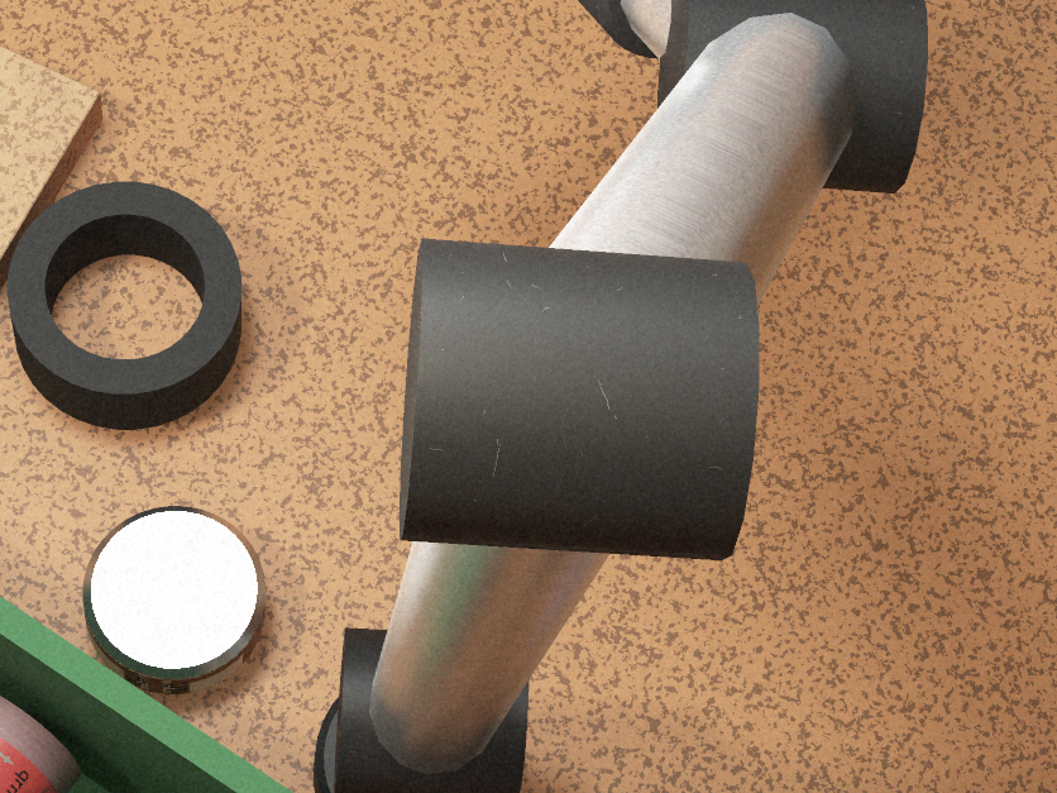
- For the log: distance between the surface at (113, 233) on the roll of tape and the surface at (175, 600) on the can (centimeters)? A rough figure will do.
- 19 cm or so.
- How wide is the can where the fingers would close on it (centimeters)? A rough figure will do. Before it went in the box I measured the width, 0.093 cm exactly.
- Roughly 8 cm. The 0.093 cm figure must have the wrong number or unit.
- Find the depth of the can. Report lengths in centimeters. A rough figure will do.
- Roughly 132 cm.
